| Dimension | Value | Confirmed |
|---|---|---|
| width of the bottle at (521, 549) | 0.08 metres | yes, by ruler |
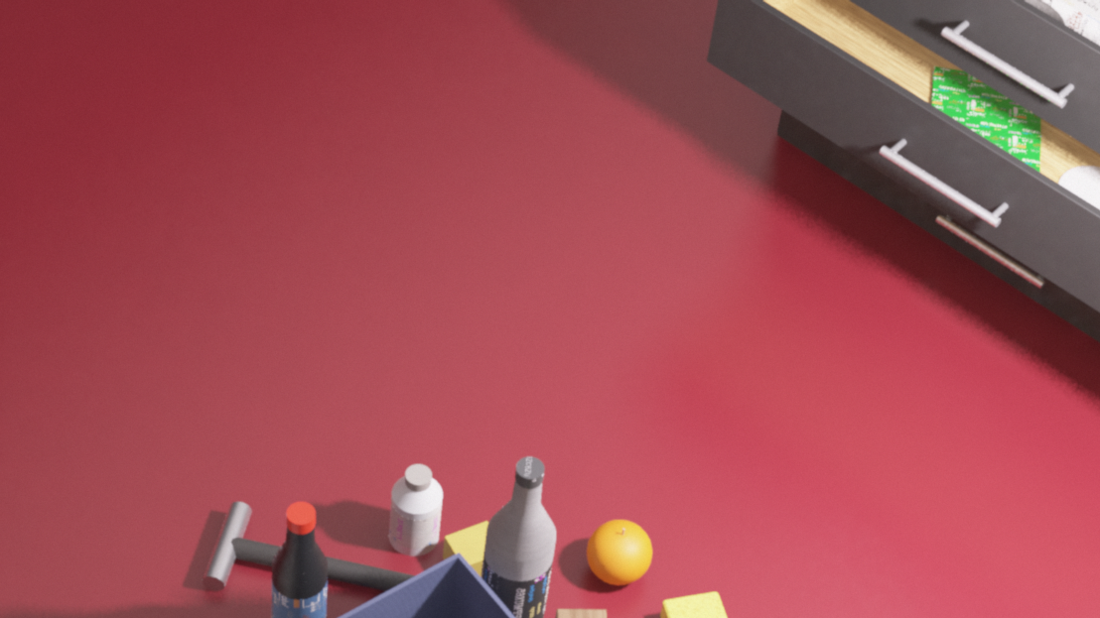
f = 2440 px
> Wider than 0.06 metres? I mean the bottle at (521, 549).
yep
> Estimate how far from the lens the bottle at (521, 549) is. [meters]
The camera sees the bottle at (521, 549) at a depth of 2.79 metres.
